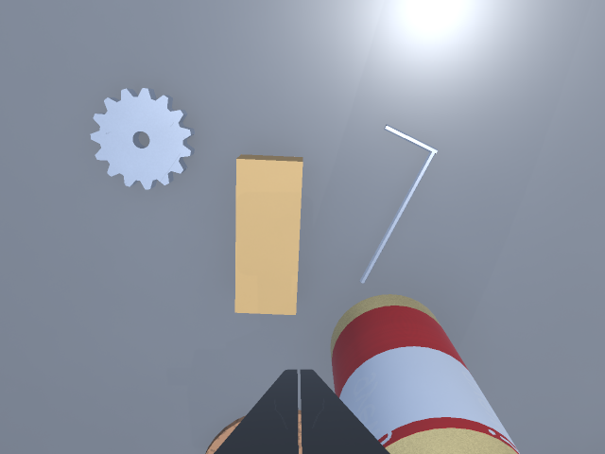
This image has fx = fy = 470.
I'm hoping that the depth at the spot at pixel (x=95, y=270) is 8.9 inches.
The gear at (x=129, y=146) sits 9.2 inches from the camera.
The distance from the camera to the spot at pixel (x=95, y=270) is 10.2 inches.
